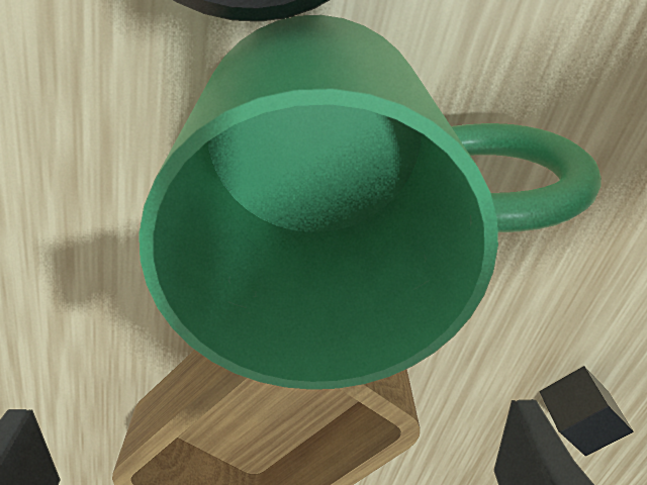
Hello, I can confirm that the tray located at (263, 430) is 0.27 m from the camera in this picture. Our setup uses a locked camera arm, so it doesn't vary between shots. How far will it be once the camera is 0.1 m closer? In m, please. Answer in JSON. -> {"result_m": 0.17}
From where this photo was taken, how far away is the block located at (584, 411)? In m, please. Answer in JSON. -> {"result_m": 0.241}
